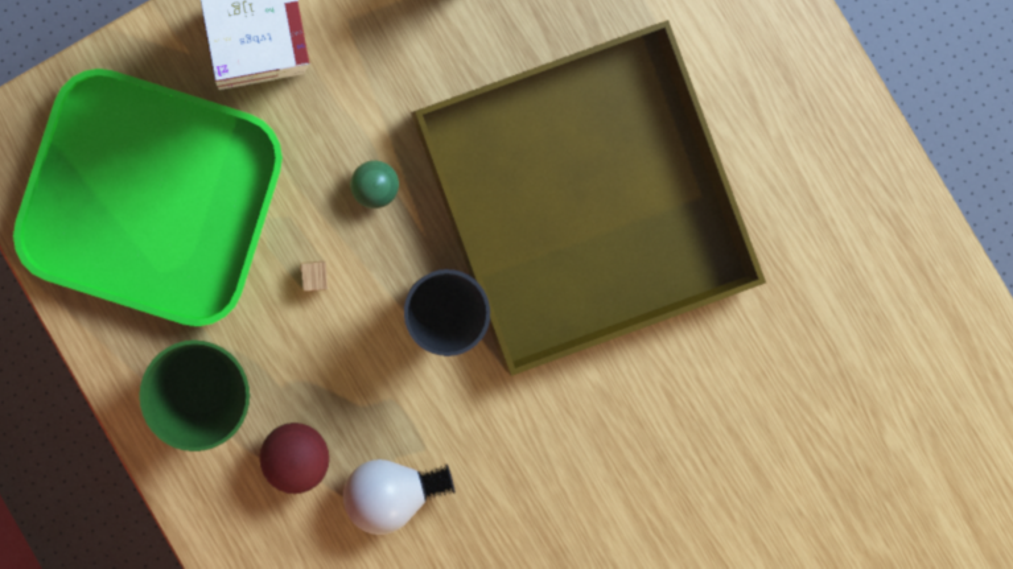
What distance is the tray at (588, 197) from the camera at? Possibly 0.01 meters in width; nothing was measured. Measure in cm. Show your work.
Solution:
Actual size ≈ 22.7 cm
Endpoints: (458, 244), (716, 150)
Size in pixels = √((716 - 458)² + (244 - 150)²) = 275 px
Focal length ≈ 2030 px
Depth = focal length · actual size / size in pixels = 2030 · 22.7 / 275 = 167.6 cm
